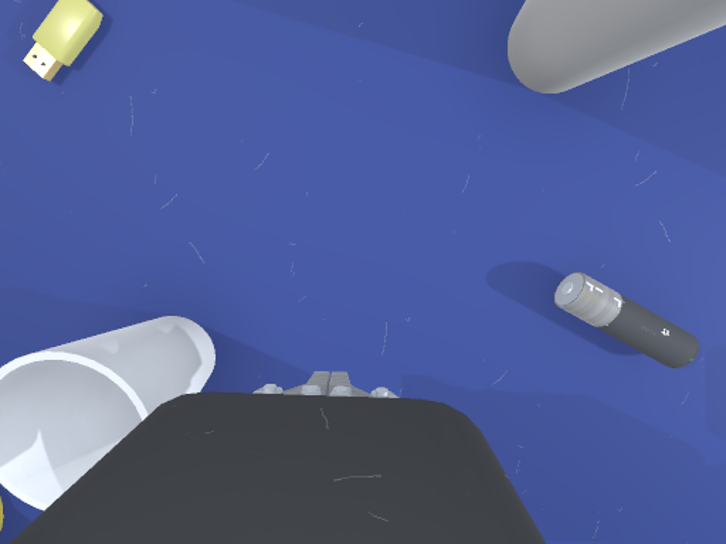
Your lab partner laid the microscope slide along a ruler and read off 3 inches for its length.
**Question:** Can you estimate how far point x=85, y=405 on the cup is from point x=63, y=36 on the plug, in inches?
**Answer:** About 7 inches.

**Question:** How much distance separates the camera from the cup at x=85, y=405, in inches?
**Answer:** About 6.8 inches.

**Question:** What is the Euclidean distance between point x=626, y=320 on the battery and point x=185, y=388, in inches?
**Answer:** About 8.4 inches.

